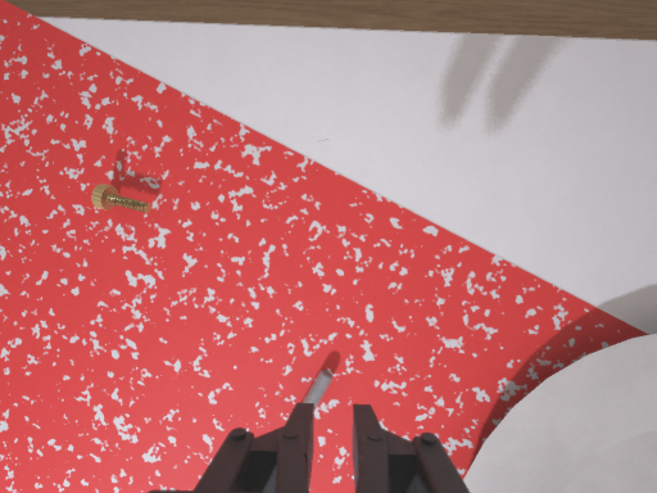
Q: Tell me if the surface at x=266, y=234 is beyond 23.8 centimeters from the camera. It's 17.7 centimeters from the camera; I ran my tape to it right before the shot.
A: No
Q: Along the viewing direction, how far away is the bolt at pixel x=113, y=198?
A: The depth is 17.3 centimeters.
